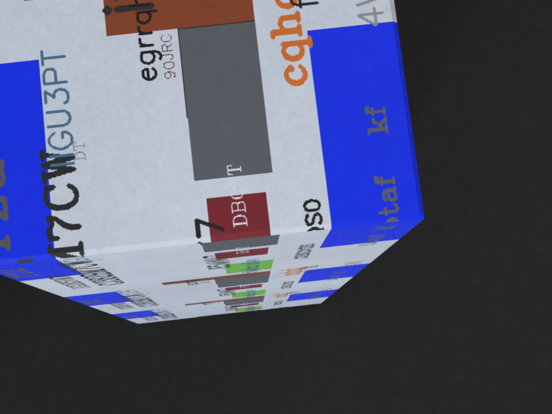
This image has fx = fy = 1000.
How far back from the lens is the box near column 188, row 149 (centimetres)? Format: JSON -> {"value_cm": 15}
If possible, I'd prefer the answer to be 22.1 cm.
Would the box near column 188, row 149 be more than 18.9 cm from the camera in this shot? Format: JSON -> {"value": false}
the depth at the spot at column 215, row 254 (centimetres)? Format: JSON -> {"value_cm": 16.5}
